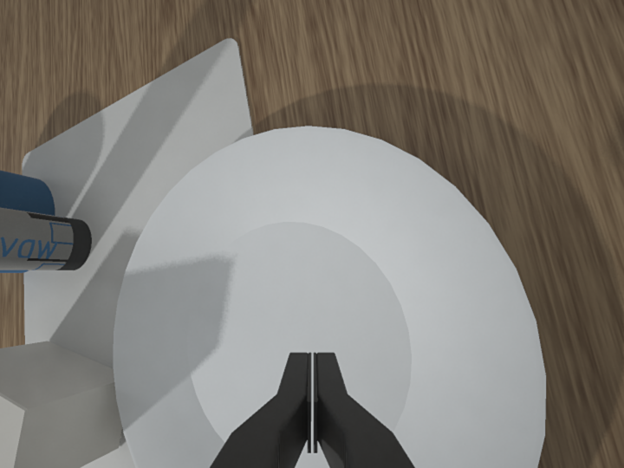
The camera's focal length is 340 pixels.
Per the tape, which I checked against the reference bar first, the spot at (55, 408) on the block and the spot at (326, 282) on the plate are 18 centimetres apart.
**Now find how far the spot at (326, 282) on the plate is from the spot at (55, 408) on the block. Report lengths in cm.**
18

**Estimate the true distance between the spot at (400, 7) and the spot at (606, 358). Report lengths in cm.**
20.9

